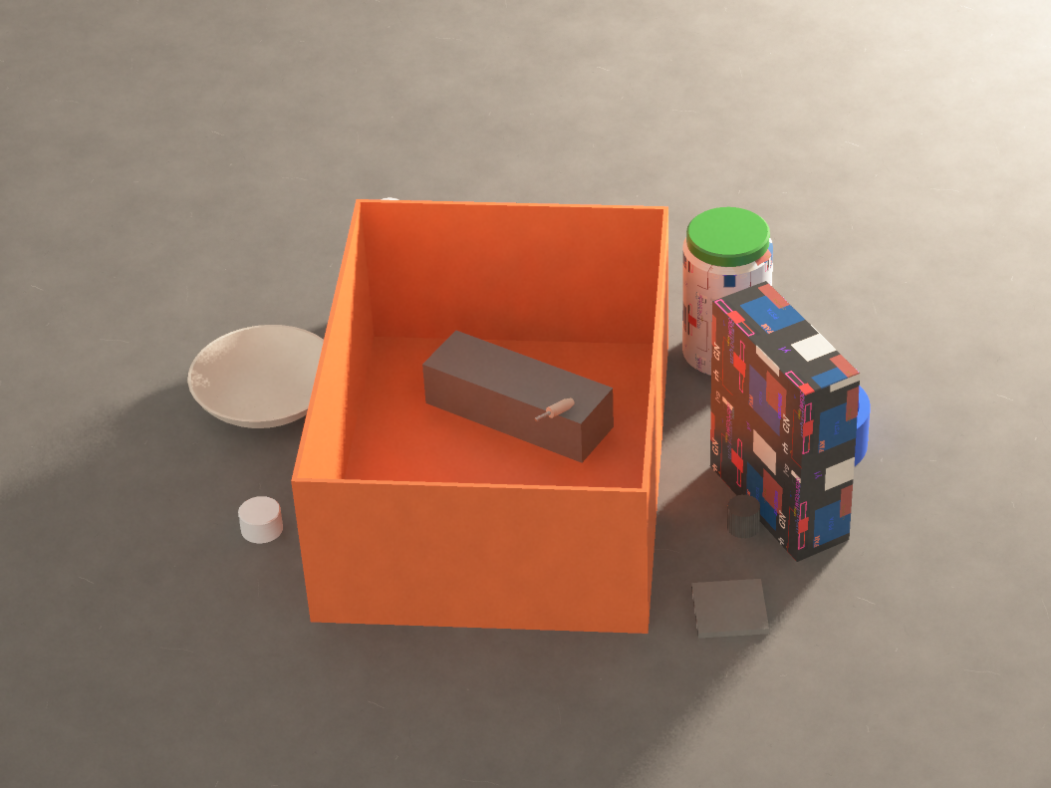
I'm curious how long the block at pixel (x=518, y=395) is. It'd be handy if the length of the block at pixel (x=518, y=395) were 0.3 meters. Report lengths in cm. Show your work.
Distance ≈ 240.0 cm
Edges: (426, 361), (609, 430)
Span in the image = sqrt((609 - 426)^2 + (430 - 361)^2) = 196 px
Focal length ≈ 2510 px
Physical span = distance * span in the image / focal length = 240.0 * 196 / 2510 = 18.7 cm
